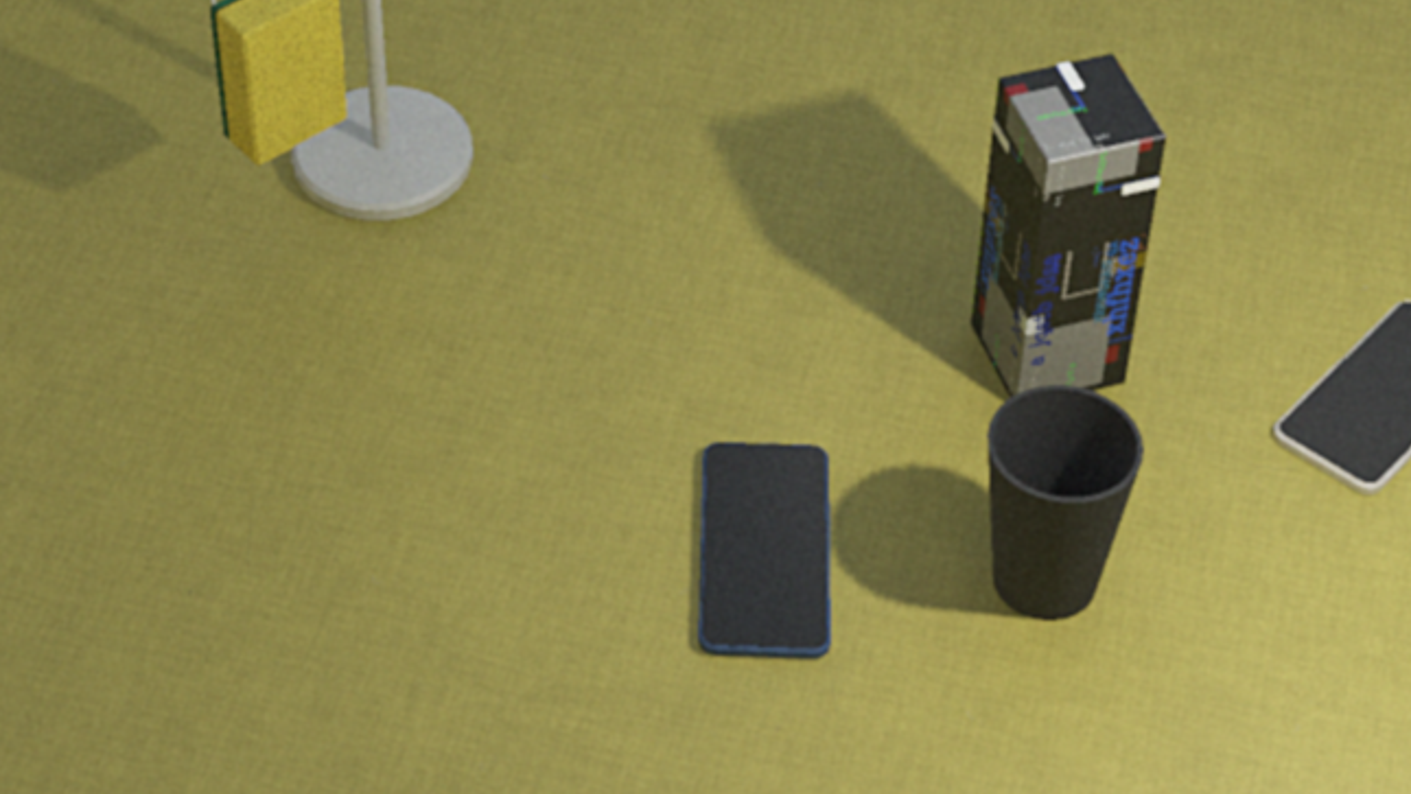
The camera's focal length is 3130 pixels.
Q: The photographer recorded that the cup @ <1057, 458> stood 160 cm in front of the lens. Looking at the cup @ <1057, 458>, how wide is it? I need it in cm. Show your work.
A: Depth = 160.0 cm (from the question)
Endpoints: (989, 503), (1125, 503)
Size in the image = 1125 - 989 = 136 px
Actual size = depth * size in the image / focal length = 160.0 * 136 / 3130 = 7.0 cm
